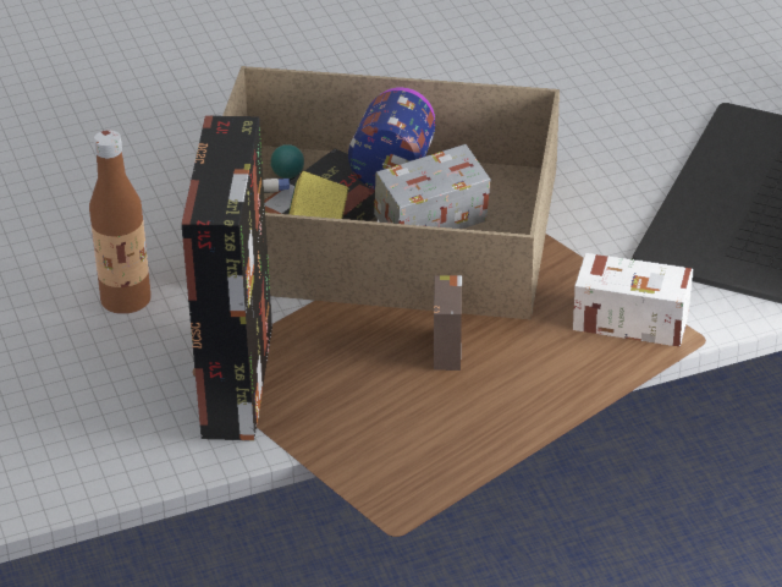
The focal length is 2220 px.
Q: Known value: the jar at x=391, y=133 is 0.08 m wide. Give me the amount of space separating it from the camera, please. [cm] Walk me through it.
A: Real size = 8.0 cm (from the question)
Endpoints: (361, 123), (424, 155)
Size in the image = √((424 - 361)² + (155 - 123)²) = 71 px
Distance = focal length × real size / size in the image = 2220 × 8.0 / 71 = 250.1 cm
